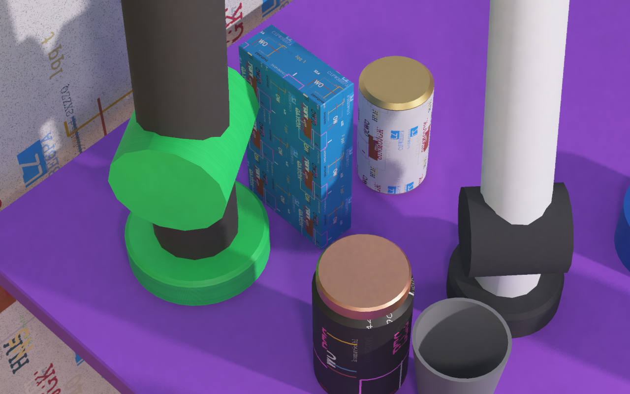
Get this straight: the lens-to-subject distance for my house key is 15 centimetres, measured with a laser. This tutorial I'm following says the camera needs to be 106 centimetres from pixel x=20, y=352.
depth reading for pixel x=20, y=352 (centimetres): 139.4
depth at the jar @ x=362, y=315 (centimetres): 95.3
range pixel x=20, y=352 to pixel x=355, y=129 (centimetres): 45.2
